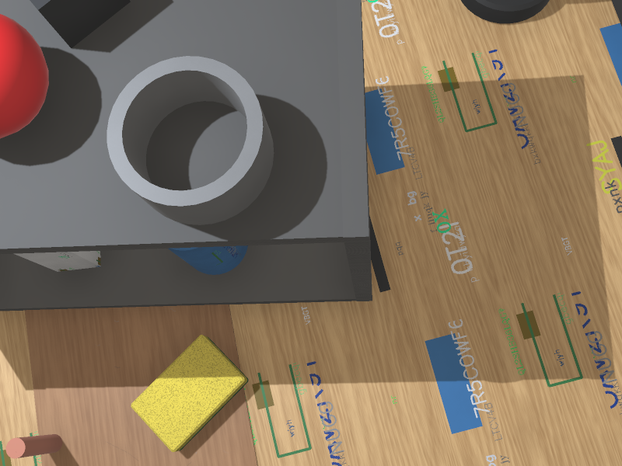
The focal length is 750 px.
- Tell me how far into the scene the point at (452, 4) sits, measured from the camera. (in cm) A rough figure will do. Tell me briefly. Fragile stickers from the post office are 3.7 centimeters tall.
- Looks like 84 centimeters.
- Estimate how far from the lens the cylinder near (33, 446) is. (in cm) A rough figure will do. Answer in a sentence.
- That's 70 centimeters.
